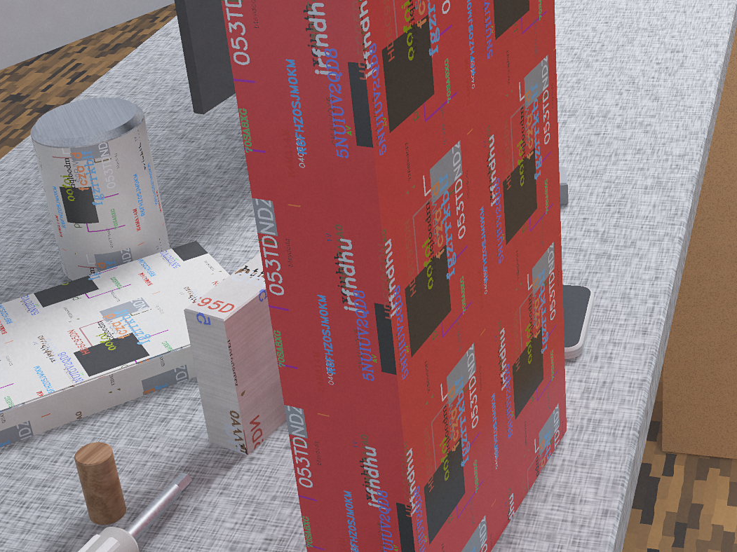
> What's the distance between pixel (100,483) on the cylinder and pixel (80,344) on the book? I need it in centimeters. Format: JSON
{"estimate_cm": 14.5}
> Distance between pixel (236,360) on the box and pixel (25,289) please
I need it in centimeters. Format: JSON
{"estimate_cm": 27}
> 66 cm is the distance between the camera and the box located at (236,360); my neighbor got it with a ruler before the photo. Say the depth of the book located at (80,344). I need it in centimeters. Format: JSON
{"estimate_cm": 75.7}
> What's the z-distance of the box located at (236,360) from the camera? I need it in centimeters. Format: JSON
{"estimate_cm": 66}
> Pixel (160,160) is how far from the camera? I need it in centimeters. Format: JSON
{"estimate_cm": 102.8}
